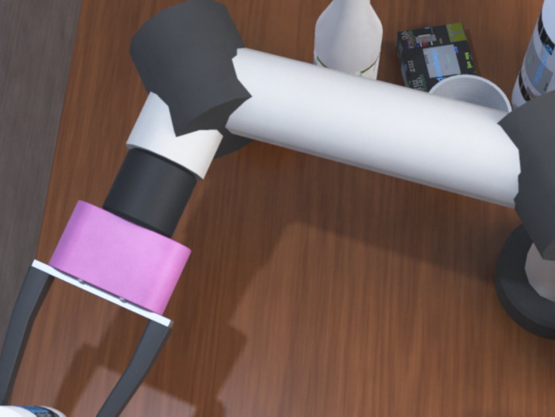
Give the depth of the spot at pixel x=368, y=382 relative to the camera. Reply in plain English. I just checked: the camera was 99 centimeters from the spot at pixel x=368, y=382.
The depth of the spot at pixel x=368, y=382 is 99 centimeters.
